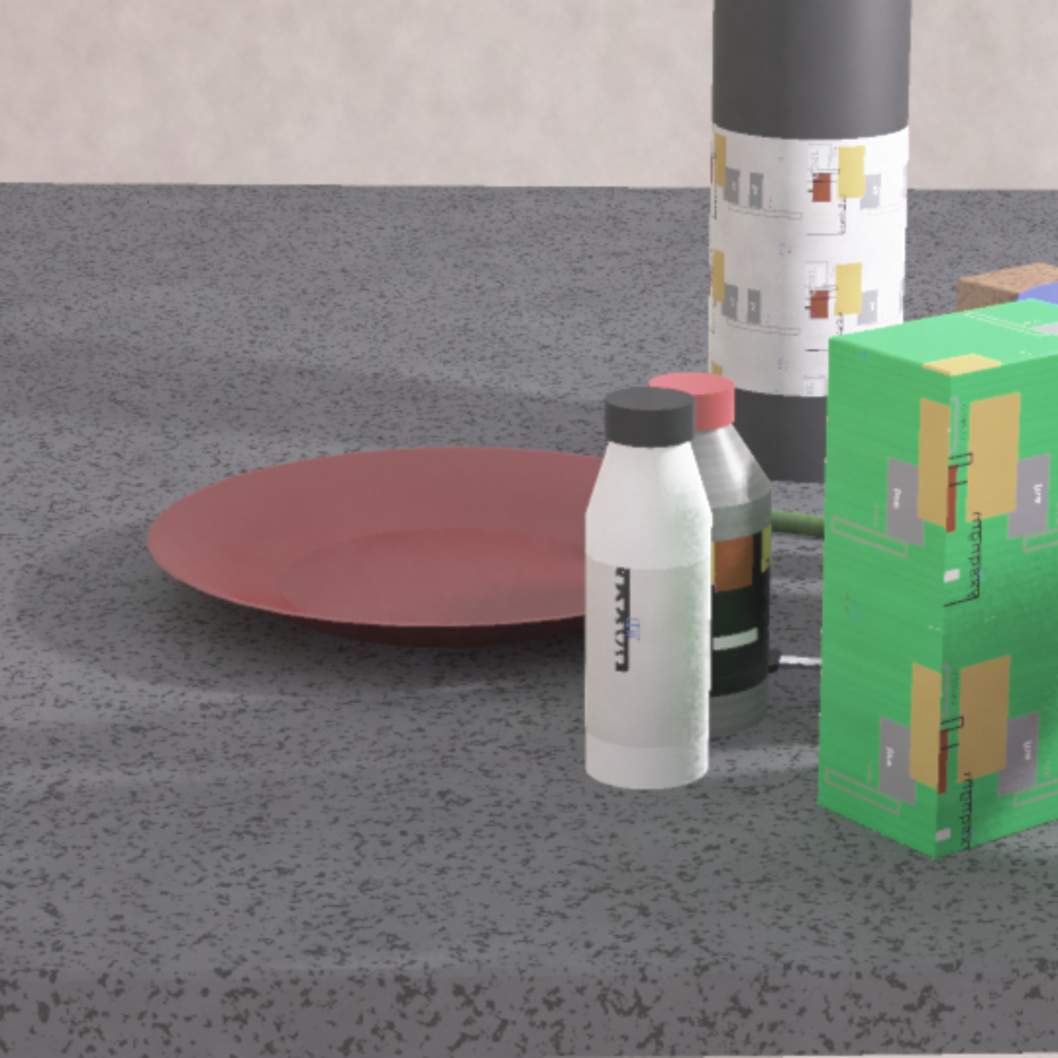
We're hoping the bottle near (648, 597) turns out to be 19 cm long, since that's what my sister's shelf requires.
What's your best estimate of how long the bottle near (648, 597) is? 13.6 cm.
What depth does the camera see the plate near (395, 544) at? 135 cm.
